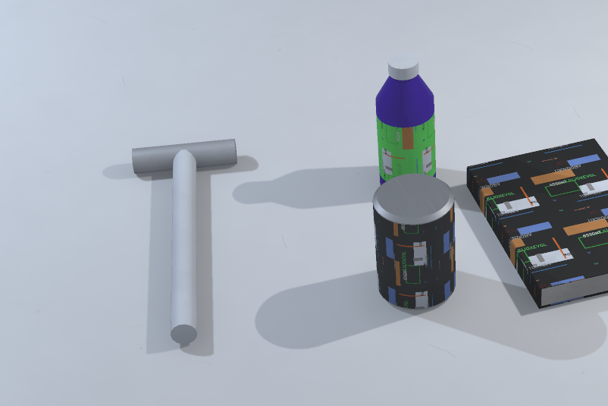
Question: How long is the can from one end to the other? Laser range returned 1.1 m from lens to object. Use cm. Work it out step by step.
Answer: Depth ≈ 110.0 cm (your figure)
Edges: (413, 174), (415, 309)
Size in pixels = √((415 − 413)² + (309 − 174)²) = 135 px
Focal length ≈ 1550 px
Actual size = depth × size in pixels ÷ focal length = 110.0 × 135 ÷ 1550 = 9.6 cm
